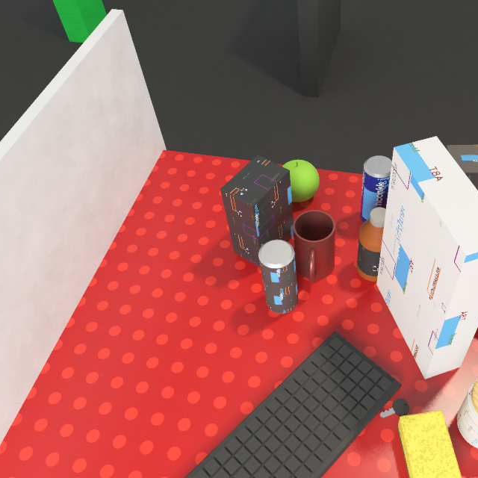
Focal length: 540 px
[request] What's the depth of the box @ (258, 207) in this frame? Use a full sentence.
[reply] In camera coordinates, the box @ (258, 207) has a depth of 81.9 cm.
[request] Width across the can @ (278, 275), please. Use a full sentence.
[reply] For the can @ (278, 275), the width is 5 cm.
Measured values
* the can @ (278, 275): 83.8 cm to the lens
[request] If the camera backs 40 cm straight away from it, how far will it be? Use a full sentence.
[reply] Going by the figure you gave, it's 123.8 cm.
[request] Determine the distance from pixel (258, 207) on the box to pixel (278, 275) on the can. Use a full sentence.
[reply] Between pixel (258, 207) on the box and pixel (278, 275) on the can, the distance is 12.1 cm.
